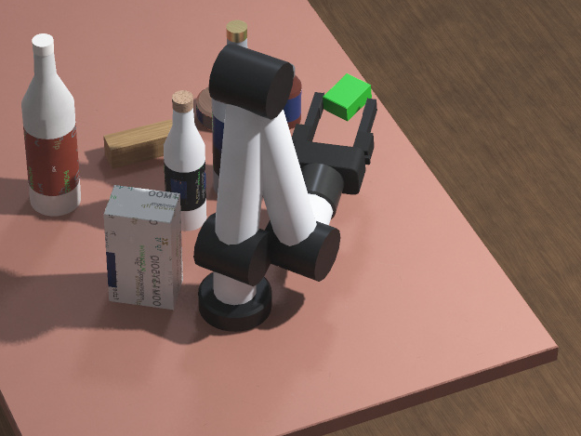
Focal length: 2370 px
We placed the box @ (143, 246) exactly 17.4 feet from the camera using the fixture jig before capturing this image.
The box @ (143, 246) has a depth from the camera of 17.4 feet.
